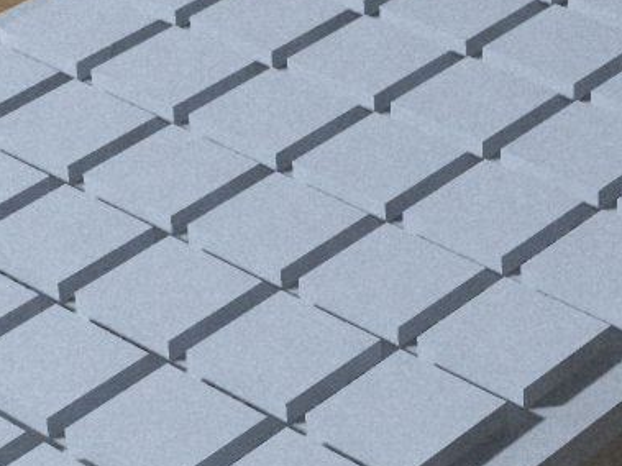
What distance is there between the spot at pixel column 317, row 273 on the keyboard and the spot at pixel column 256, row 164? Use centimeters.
Just about 2.6 cm.
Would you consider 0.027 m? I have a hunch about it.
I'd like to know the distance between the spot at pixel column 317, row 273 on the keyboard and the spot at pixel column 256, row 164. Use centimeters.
About 2.6 cm.
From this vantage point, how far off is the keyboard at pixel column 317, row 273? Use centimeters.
Close to 31.7 cm.
